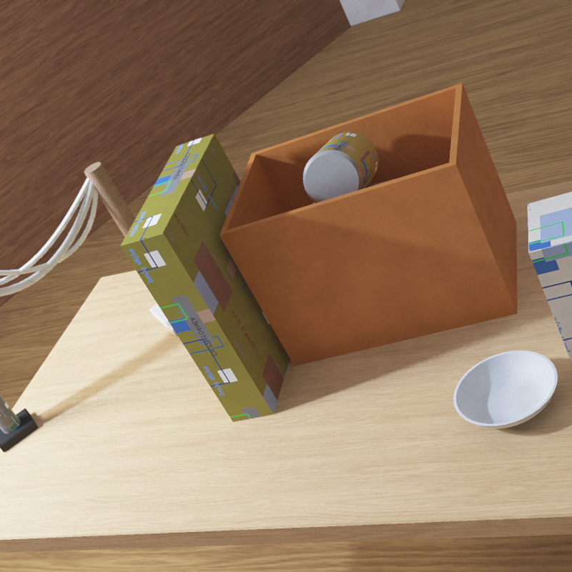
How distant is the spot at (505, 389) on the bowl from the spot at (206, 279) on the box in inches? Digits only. 14.4
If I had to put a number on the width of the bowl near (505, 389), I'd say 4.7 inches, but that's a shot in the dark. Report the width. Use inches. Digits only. 4.5
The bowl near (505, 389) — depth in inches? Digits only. 44.3
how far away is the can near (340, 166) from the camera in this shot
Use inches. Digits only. 47.8
